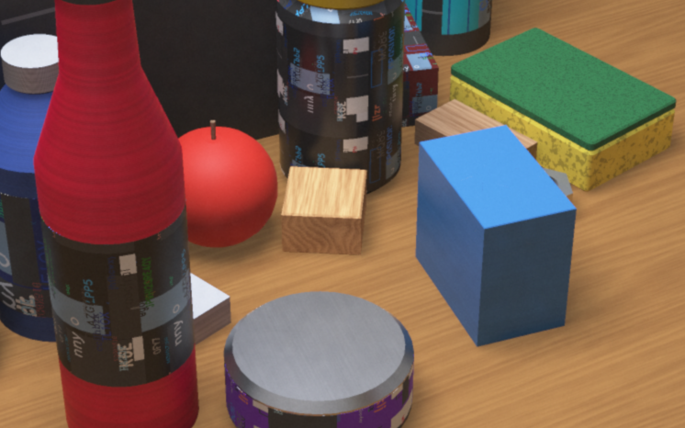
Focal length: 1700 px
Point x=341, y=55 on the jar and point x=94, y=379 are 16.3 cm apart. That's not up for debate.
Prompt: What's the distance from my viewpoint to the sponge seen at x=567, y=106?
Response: 67.1 cm.

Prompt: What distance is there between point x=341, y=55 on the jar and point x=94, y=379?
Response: 16.3 cm.

